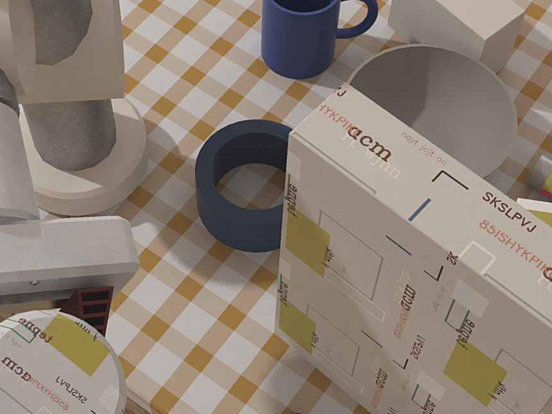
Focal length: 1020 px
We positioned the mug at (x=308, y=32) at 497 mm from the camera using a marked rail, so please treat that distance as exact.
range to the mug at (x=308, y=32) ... 497 mm.
